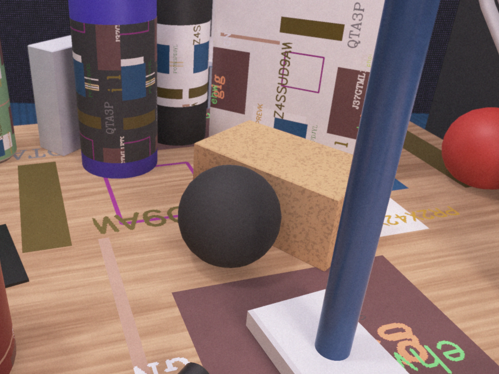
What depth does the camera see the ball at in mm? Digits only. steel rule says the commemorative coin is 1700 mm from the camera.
305

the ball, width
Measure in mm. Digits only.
63

